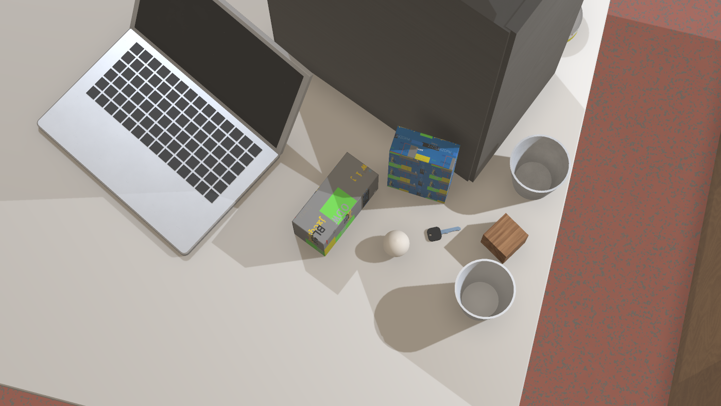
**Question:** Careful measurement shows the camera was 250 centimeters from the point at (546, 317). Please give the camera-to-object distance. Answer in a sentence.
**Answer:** Seen from the camera, the point at (546, 317) lies at a depth of 250 centimeters.

